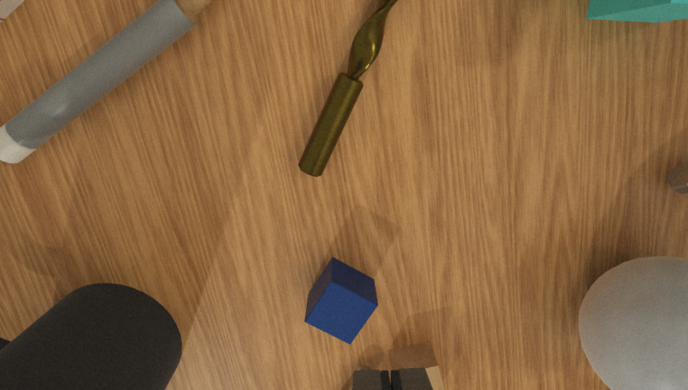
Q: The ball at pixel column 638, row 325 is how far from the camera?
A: The ball at pixel column 638, row 325 sits about 155 mm away.
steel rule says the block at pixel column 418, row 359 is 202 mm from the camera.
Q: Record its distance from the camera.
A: The answer is 202 mm.
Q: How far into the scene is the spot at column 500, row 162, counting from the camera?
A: That's 185 mm.
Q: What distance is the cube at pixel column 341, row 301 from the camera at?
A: The depth is 178 mm.
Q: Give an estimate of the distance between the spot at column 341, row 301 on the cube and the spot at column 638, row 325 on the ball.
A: 115 mm
